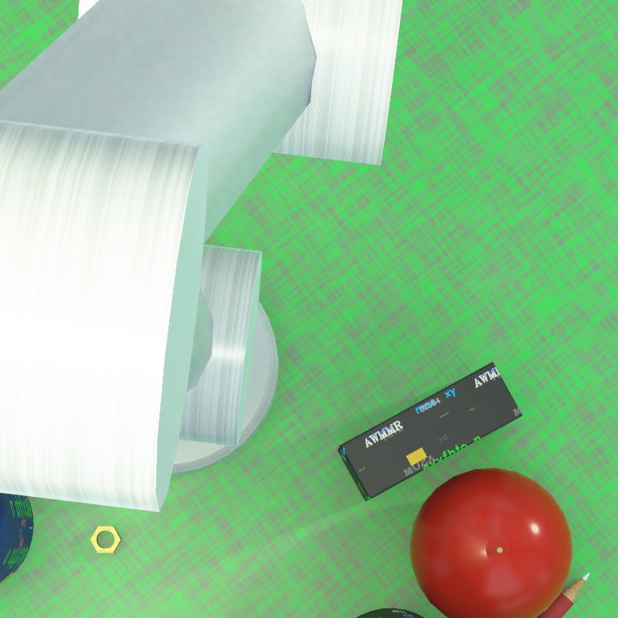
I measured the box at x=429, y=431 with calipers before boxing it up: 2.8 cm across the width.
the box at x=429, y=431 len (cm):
8.3
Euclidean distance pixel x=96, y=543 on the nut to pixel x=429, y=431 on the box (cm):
17.8
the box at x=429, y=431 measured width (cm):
2.8
